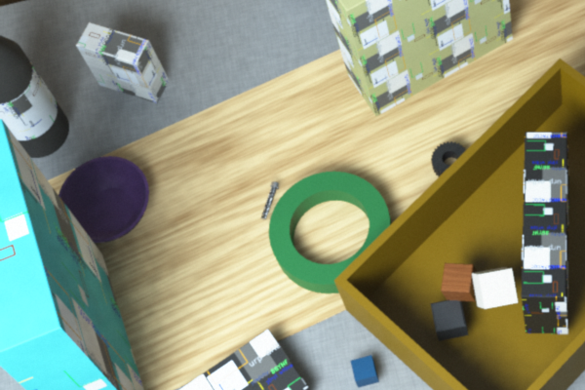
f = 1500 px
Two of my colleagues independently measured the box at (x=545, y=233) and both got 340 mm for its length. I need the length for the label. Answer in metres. 0.34 meters
